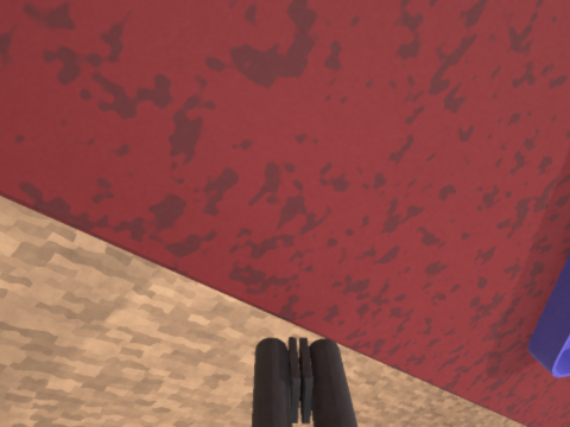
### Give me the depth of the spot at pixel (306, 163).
approximately 10.5cm

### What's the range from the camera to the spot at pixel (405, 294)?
approximately 15.5cm

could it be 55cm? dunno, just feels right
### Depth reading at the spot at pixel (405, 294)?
approximately 15.5cm

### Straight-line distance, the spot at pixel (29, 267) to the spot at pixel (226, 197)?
approximately 112.5cm

